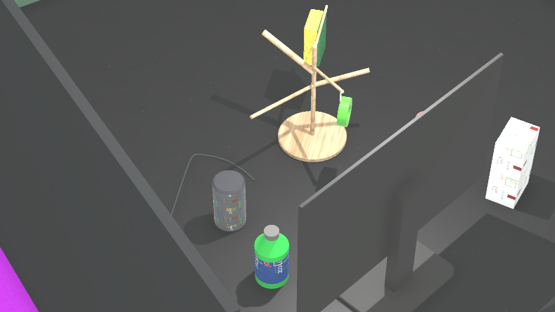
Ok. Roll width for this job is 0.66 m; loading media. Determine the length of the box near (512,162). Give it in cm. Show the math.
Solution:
Depth ≈ 257.3 cm
Edges: (502, 204), (521, 120)
Apparent size = √((521 − 502)² + (204 − 120)²) = 86 px
Focal length ≈ 1240 px
Physical size = depth × apparent size ÷ focal length = 257.3 × 86 ÷ 1240 = 17.8 cm
